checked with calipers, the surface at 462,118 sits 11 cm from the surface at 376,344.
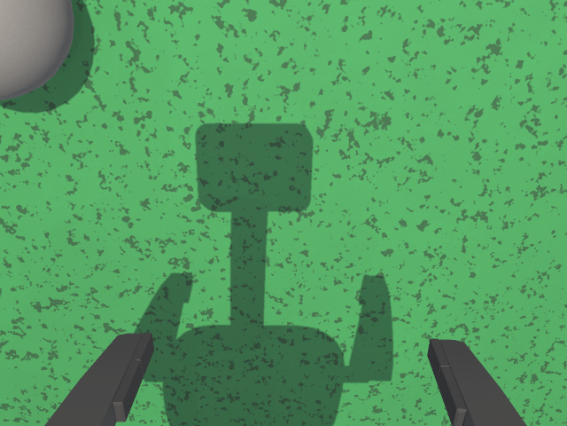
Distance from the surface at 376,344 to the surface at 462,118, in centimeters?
Using the given value, 11 centimeters.

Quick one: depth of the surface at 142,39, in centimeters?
Depth: 16.9 centimeters.

